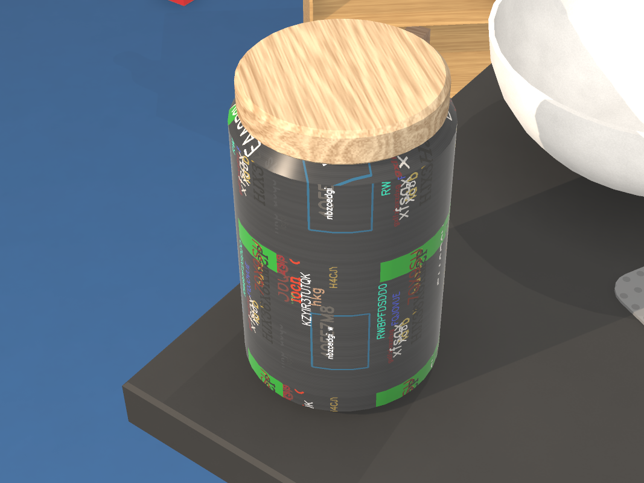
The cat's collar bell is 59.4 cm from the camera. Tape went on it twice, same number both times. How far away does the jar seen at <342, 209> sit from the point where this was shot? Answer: about 40.8 cm
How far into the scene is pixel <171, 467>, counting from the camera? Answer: about 148.4 cm
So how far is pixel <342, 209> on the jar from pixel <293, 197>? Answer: about 1.8 cm
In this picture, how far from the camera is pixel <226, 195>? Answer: about 191.9 cm
